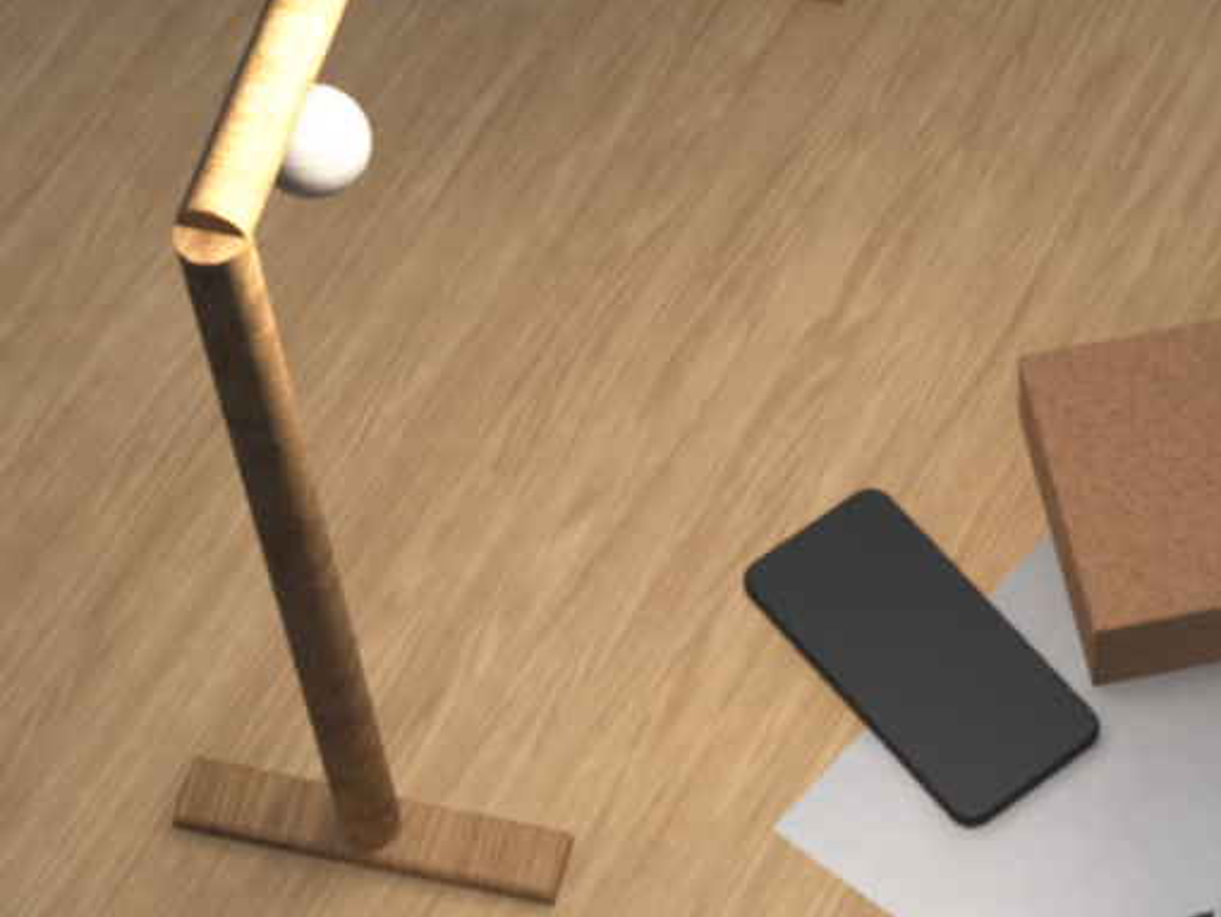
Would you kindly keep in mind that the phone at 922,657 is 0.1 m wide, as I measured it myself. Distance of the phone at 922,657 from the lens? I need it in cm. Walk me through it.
True span = 10.0 cm, as given
Edges: (857, 714), (984, 597)
Span in the image = √((984 − 857)² + (714 − 597)²) = 173 px
Focal length ≈ 4160 px
Depth = focal length × true span ÷ span in the image = 4160 × 10.0 ÷ 173 = 240.5 cm
